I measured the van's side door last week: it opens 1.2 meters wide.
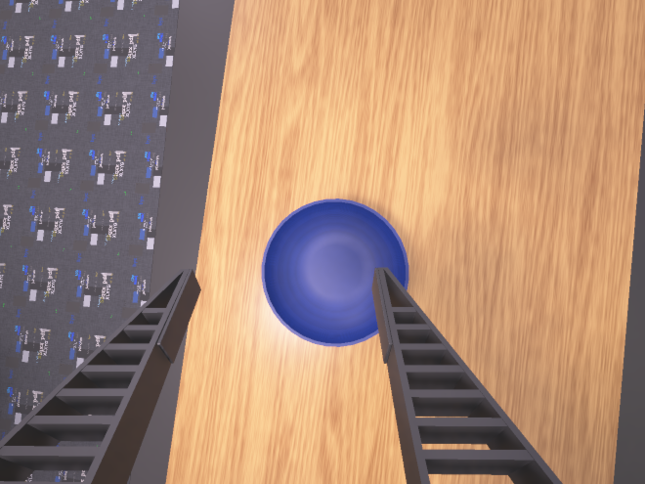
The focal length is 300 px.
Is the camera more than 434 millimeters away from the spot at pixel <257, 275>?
No

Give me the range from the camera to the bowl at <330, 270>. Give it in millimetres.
Roughly 324 millimeters from the viewpoint.

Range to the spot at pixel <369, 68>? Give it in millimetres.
Roughly 340 millimeters.

